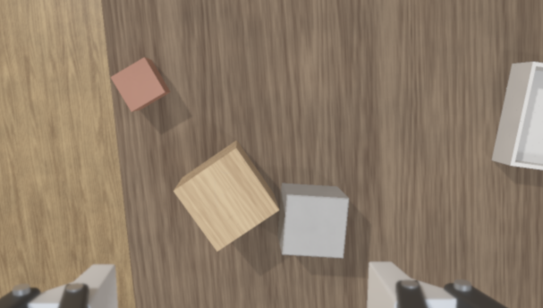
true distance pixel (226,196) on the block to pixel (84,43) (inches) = 42.1
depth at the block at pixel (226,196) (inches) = 13.9
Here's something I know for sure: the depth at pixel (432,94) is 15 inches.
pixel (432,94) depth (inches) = 15
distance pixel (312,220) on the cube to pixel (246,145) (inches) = 3.2
